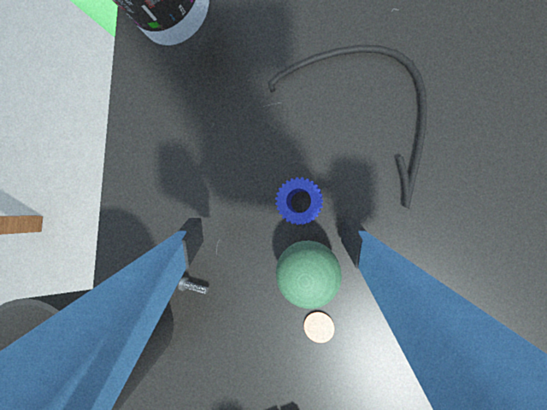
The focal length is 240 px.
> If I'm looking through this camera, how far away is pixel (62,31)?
Approx. 1.308 m
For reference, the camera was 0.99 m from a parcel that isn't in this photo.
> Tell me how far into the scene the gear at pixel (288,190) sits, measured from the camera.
Approx. 0.149 m
